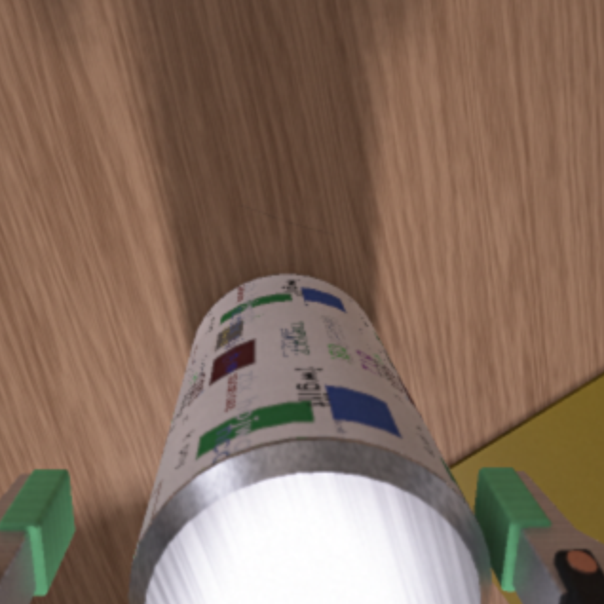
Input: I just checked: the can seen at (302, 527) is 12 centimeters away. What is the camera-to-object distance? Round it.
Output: 12 centimeters
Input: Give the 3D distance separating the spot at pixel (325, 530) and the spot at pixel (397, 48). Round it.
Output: 18 centimeters
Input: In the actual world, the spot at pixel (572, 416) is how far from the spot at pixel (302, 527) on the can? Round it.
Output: 20 centimeters
